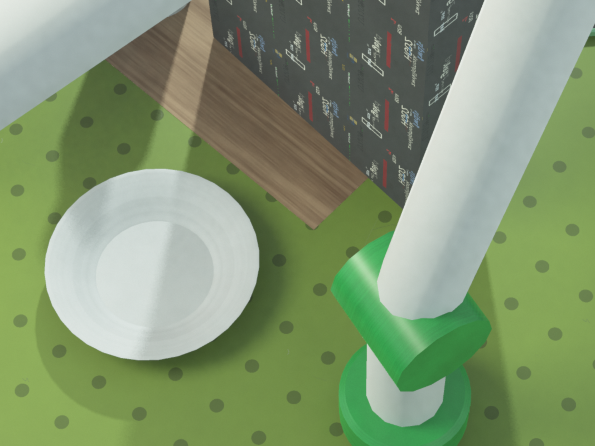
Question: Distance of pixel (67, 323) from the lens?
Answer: Roughly 107 cm from the viewpoint.

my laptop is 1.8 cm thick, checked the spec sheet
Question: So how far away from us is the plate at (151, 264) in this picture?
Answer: The plate at (151, 264) sits about 110.7 cm away.

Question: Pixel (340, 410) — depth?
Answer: 102.7 cm or so.

